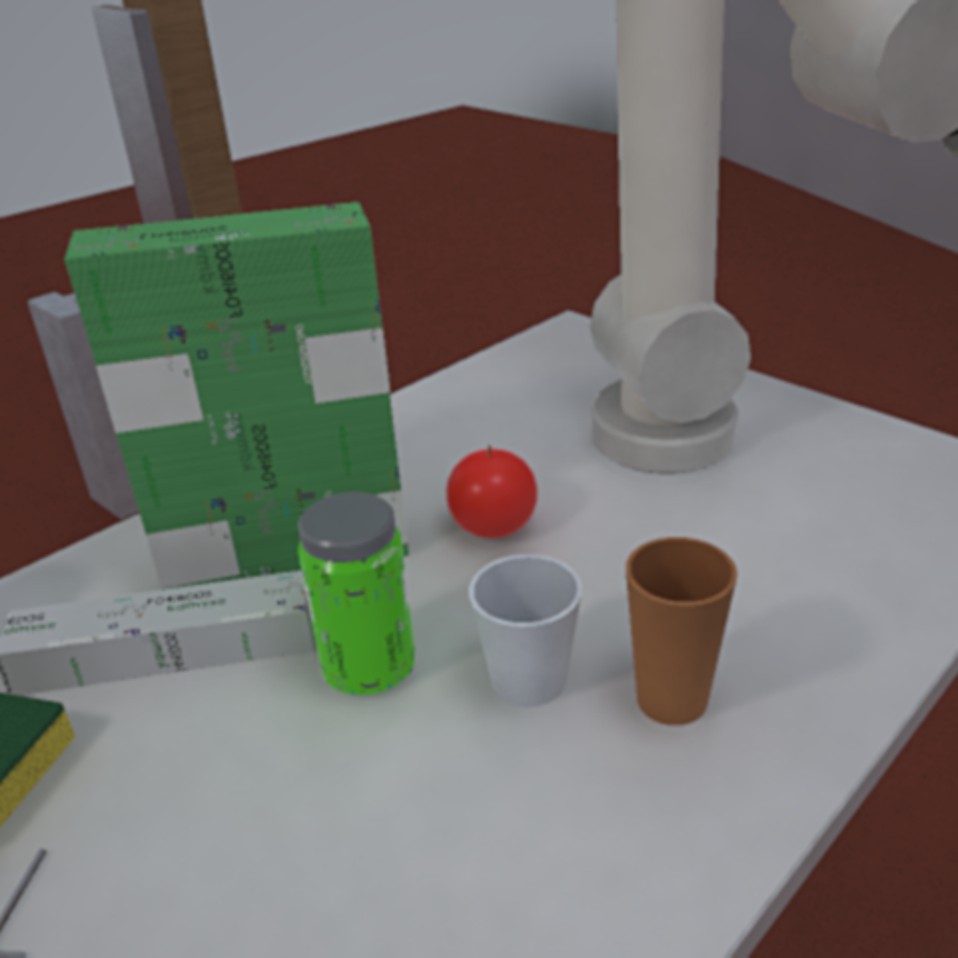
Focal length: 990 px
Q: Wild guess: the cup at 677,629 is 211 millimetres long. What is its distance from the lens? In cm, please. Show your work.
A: Physical span ≈ 11.7 cm
Edge pixels: (680, 537), (680, 723)
Apparent span = 723 − 537 = 186 px
Distance = focal length × physical span / apparent span = 990 × 11.7 / 186 = 62.3 cm
